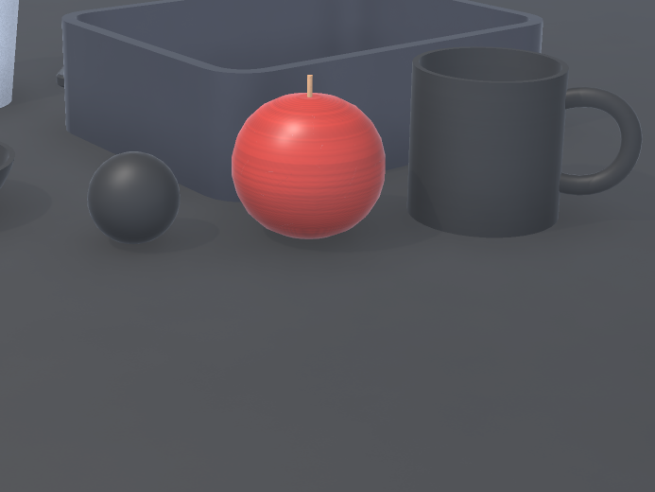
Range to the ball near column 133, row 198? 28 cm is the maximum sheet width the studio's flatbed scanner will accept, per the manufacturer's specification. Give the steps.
Actual size ≈ 4.1 cm
Endpoints: (87, 197), (179, 197)
Size in pixels = 179 − 87 = 92 px
Focal length ≈ 1320 px
Distance from the camera = focal length × actual size / size in pixels = 1320 × 4.1 / 92 = 58.8 cm
